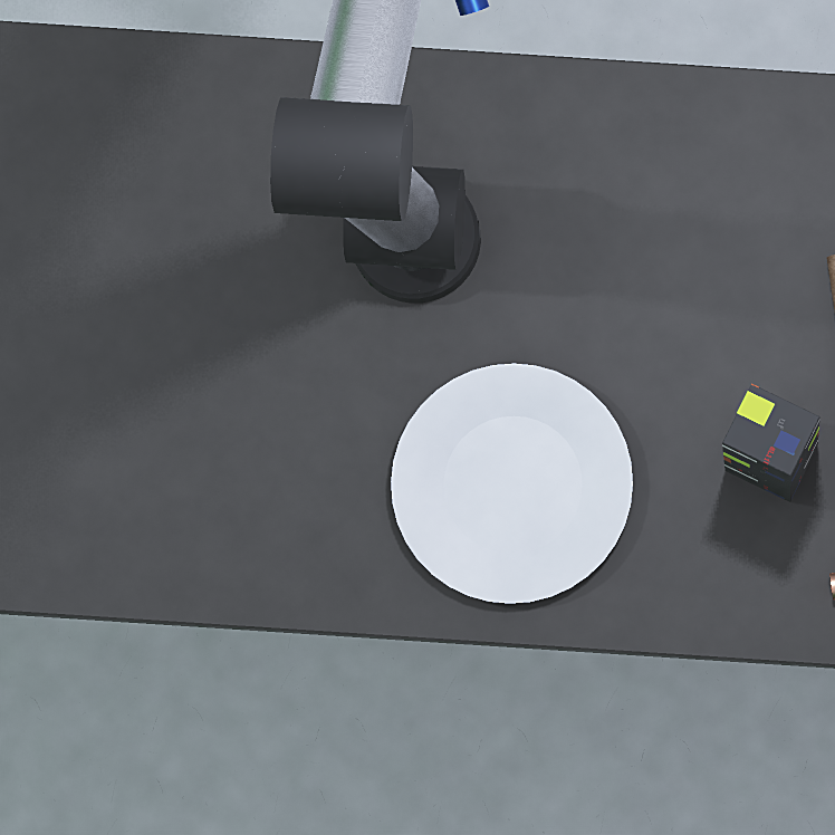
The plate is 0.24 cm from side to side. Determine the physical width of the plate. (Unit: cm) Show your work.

0.24 cm can't be right, so I'll go by the picture.
Depth ≈ 396.3 cm
Opposite edges: (426, 568), (596, 399)
Size in pixels = √((596 − 426)² + (568 − 399)²) = 240 px
Focal length ≈ 3990 px
Real size = depth × size in pixels / focal length = 396.3 × 240 / 3990 = 23.8 cm
